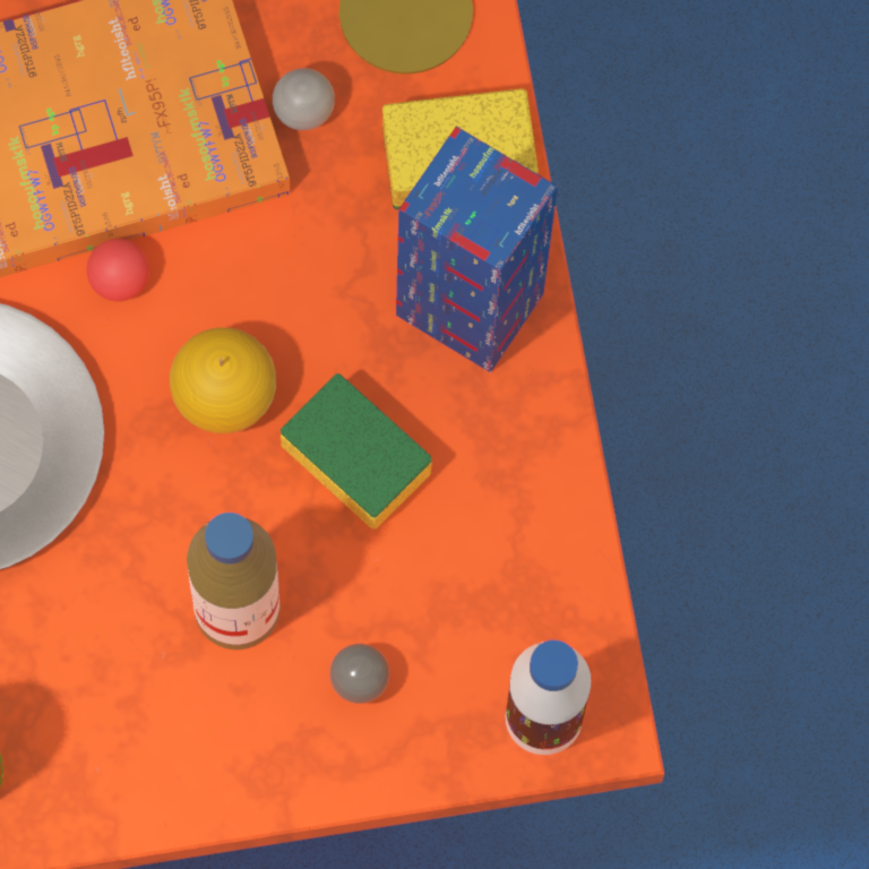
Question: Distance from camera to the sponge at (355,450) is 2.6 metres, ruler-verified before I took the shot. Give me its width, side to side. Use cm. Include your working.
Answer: Depth = 260.0 cm (as stated)
Endpoints: (325, 484), (386, 416)
Size in pixels = sqrt((386 - 325)^2 + (484 - 416)^2) = 91 px
Focal length ≈ 3930 px
Real size = depth * size in pixels / focal length = 260.0 * 91 / 3930 = 6.0 cm
